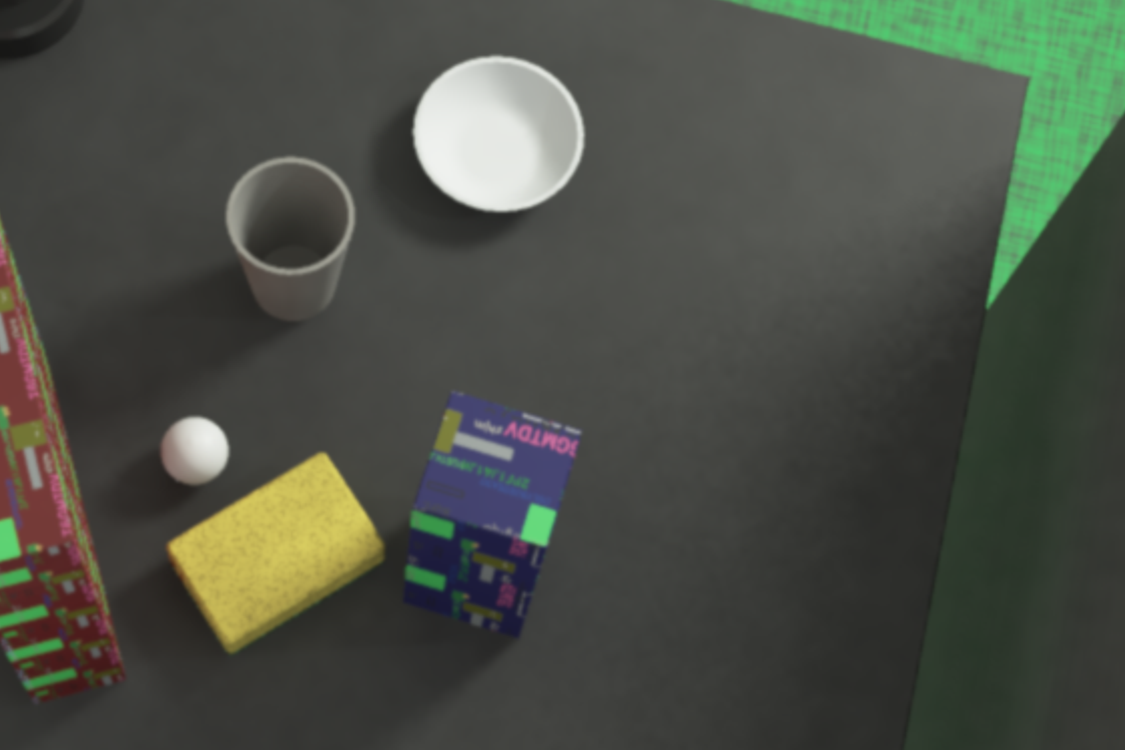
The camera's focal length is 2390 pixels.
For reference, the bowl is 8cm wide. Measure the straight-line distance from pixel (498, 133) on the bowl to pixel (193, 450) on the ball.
around 22cm
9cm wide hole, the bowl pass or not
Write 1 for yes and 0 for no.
1
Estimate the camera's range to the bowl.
around 116cm
